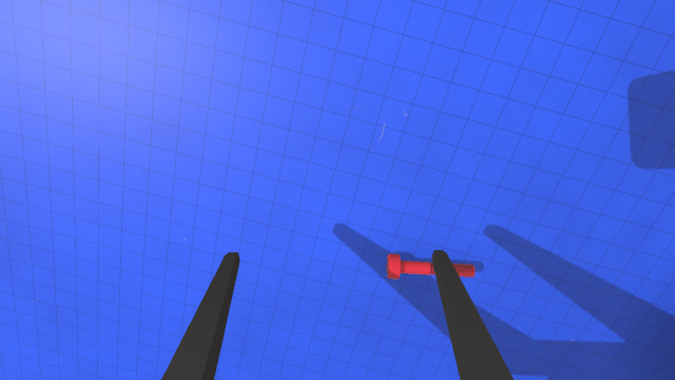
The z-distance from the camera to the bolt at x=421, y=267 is 15.2 centimetres.
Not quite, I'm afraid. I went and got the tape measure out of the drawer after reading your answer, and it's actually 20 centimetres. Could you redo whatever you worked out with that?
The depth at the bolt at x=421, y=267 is 20 centimetres.
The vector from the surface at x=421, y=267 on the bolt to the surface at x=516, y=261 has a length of 6.1 centimetres.
